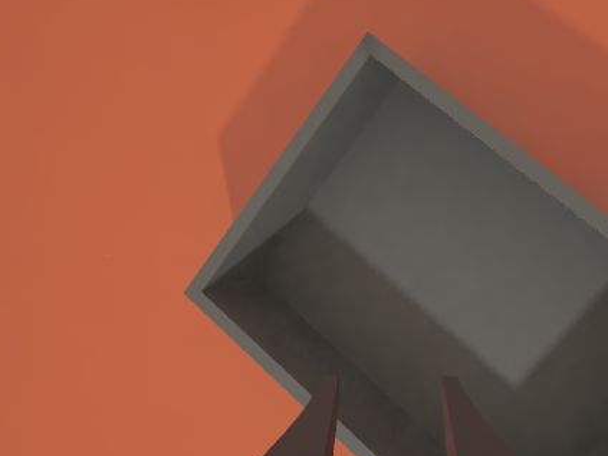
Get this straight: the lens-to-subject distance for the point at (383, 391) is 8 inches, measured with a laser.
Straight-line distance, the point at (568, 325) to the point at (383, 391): 3 inches.
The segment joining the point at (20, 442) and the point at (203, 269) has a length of 6 inches.
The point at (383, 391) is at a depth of 8 inches.
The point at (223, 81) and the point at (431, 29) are 3 inches apart.
